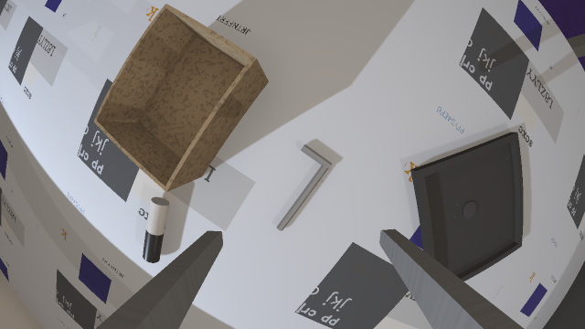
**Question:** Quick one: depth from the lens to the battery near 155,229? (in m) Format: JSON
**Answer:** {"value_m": 0.2}

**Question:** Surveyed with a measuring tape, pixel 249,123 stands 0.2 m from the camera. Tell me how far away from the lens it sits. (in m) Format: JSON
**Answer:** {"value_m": 0.2}

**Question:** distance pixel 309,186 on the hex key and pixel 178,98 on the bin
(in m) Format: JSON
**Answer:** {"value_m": 0.14}

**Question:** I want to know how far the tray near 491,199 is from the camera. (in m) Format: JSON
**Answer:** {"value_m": 0.2}

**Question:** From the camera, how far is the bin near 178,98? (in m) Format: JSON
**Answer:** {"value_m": 0.2}

